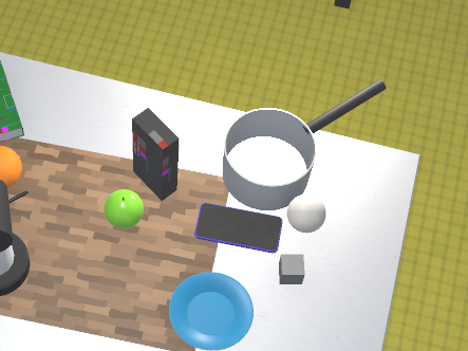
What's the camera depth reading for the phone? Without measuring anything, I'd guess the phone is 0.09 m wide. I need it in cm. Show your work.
Actual size ≈ 7.3 cm
Edges: (235, 246), (242, 209)
Size in the image = √((242 − 235)² + (246 − 209)²) = 38 px
Focal length ≈ 1060 px
Distance from the camera = focal length × actual size ÷ size in the image = 1060 × 7.3 ÷ 38 = 203.6 cm
